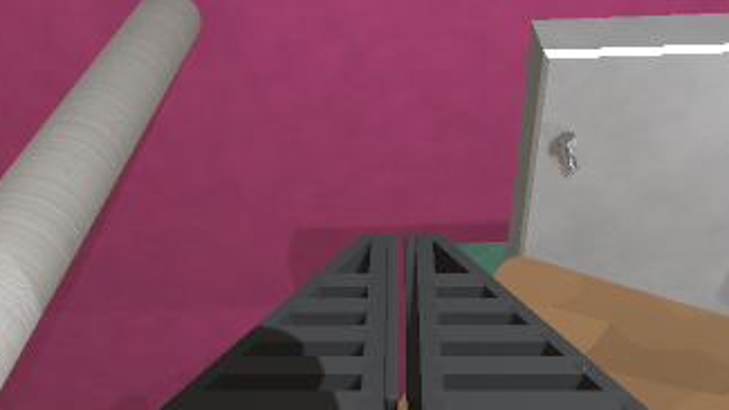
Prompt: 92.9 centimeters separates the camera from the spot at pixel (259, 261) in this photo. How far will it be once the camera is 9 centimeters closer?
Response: 83.9 centimeters

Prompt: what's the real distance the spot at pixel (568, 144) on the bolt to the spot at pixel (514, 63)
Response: 56.5 centimeters

